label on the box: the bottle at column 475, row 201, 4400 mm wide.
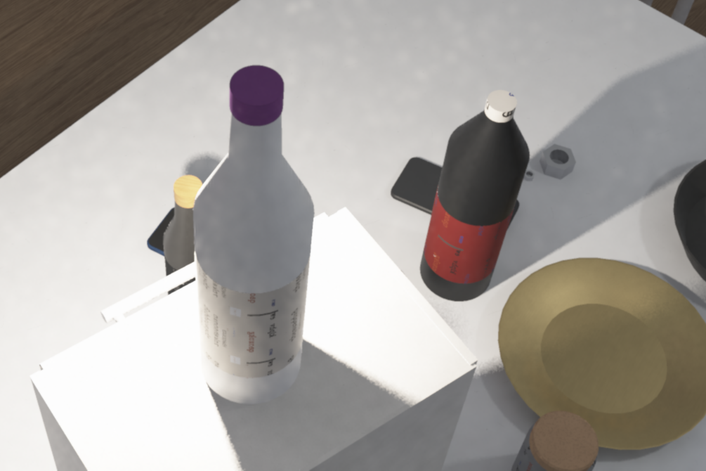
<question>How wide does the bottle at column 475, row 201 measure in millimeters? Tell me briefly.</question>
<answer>About 85 mm, going by the photo. Is 4400 mm a typo?</answer>
